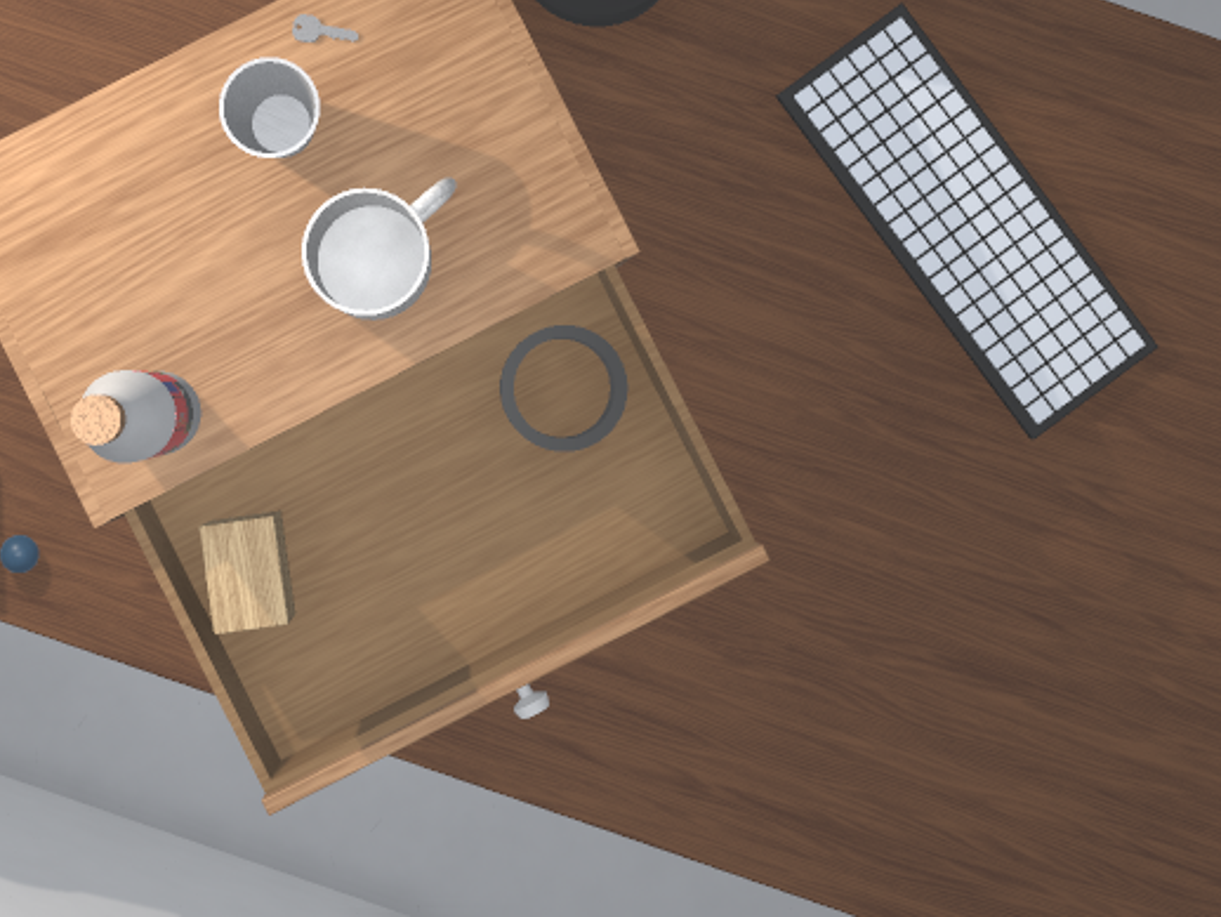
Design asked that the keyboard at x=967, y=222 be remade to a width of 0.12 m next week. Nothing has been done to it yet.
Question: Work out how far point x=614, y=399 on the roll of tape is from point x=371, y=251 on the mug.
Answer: Approx. 0.22 m.

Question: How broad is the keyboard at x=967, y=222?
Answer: Approx. 0.13 m.

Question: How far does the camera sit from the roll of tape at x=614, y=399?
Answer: Approx. 1.39 m.

